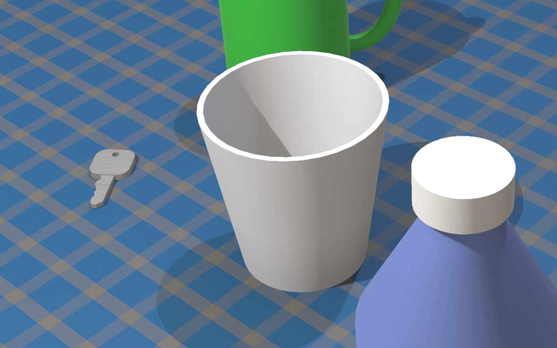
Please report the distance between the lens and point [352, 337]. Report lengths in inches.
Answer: 23.5
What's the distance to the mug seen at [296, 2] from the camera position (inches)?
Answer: 26.9
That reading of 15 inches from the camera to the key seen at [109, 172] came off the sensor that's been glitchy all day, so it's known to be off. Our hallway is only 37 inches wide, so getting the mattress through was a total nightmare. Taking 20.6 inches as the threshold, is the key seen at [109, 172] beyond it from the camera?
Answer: Yes.
